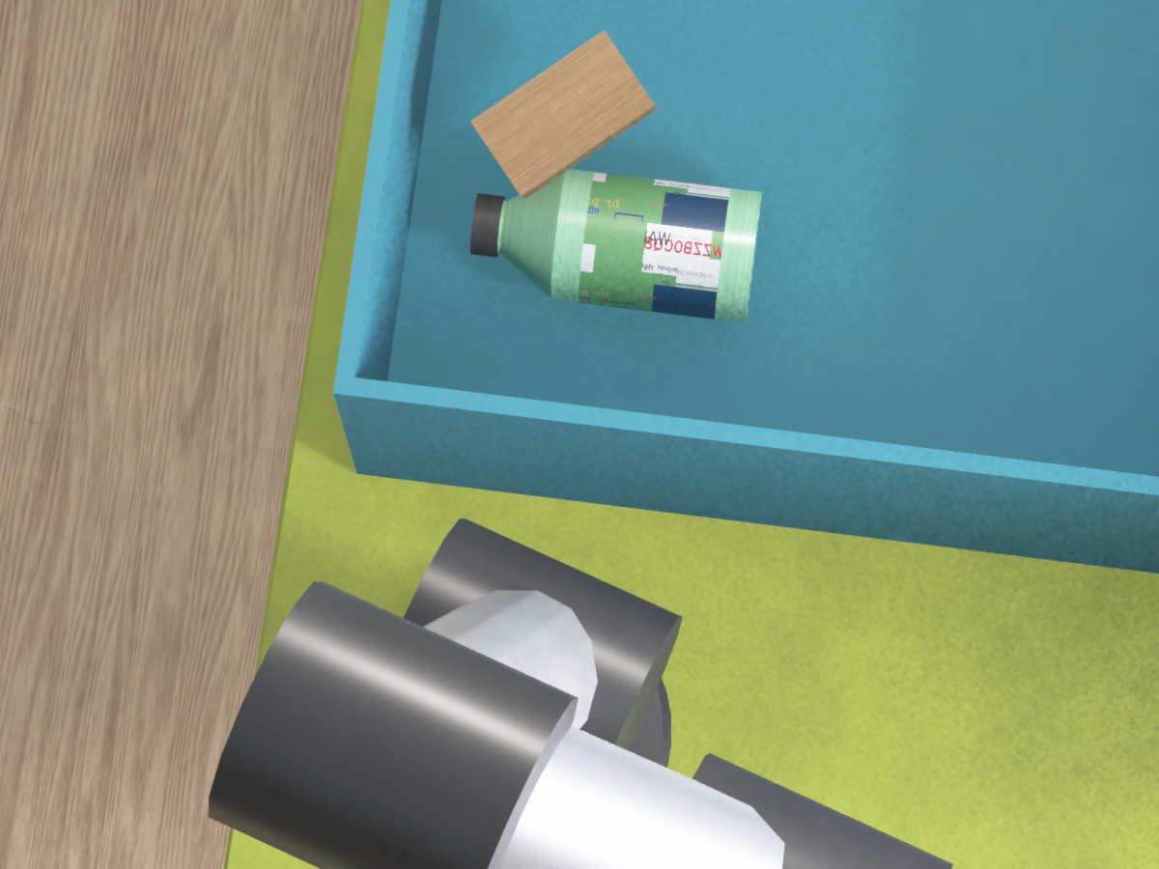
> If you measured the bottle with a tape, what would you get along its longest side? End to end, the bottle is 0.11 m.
0.11 m
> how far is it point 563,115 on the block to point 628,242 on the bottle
about 0.06 m
